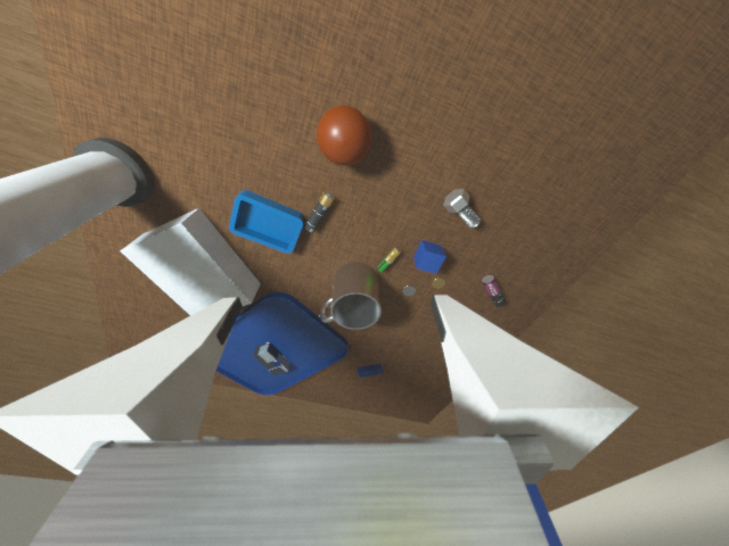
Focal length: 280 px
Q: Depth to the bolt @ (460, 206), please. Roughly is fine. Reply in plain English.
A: Close to 0.4m.
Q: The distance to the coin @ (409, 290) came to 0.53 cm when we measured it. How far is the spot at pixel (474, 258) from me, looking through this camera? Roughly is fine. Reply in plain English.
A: Approximately 0.49m.
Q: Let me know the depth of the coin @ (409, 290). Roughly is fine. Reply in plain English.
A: That 0.53 cm doesn't fit this picture. I'd estimate 0.53m.
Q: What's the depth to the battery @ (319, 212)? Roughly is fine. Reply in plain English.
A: Roughly 0.42m from the viewpoint.
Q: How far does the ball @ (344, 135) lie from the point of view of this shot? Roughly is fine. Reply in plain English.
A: Estimated at 0.31m.
